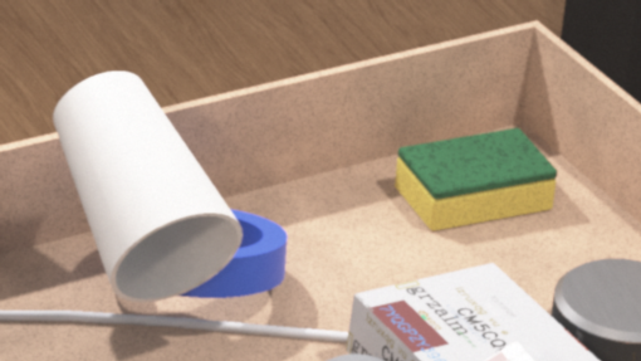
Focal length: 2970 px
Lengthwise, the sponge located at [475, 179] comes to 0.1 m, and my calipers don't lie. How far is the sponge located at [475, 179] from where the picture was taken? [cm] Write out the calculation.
Real size: about 10.0 cm (given)
Edge pixels: (400, 192), (553, 166)
Size in the image = sqrt((553 - 400)^2 + (192 - 166)^2) = 155 px
Distance from the camera = focal length * real size / size in the image = 2970 * 10.0 / 155 = 191.6 cm
